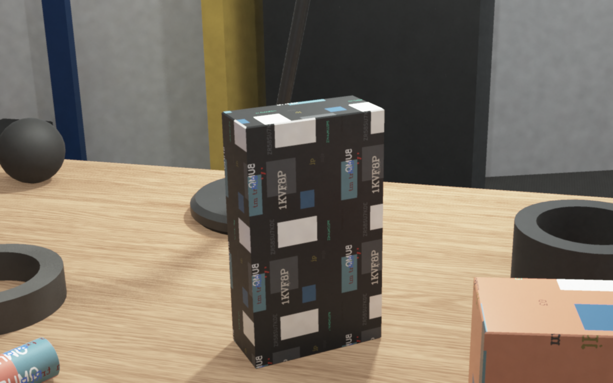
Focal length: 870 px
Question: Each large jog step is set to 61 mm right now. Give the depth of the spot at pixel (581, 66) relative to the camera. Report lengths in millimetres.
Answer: About 3226 mm.

